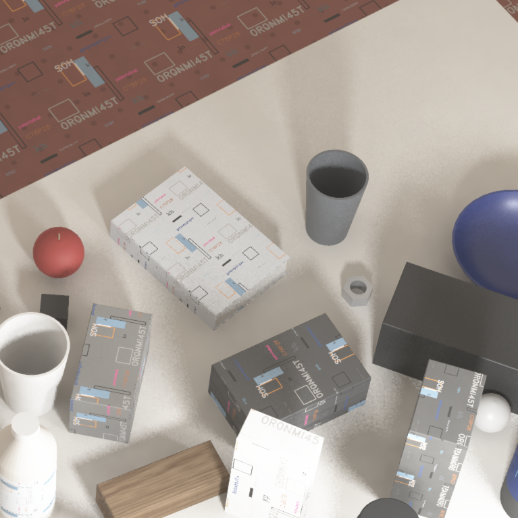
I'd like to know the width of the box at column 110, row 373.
Approximately 0.07 m.
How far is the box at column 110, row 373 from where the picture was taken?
Approximately 2.56 m.
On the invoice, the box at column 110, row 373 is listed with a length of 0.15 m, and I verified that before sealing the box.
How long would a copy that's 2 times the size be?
0.3 m.
